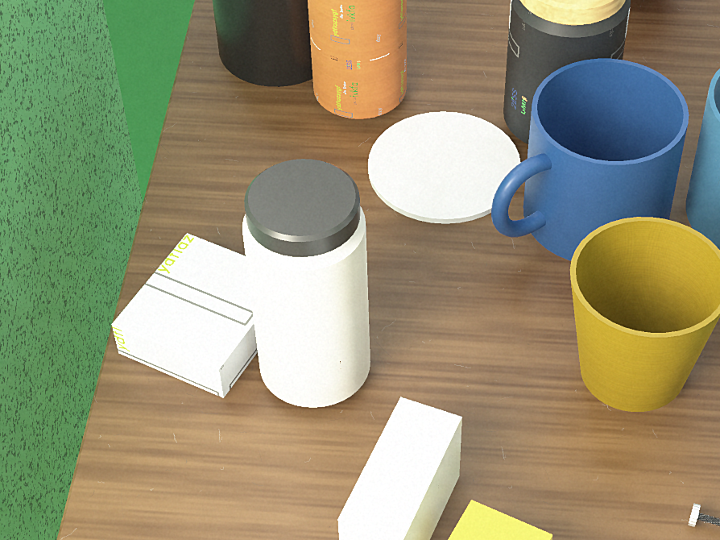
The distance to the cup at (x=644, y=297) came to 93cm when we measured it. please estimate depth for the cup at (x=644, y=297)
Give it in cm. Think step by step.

Distance from the camera = 93.0 cm (your figure)
There's nothing to calculate: the depth is 93.0 cm.
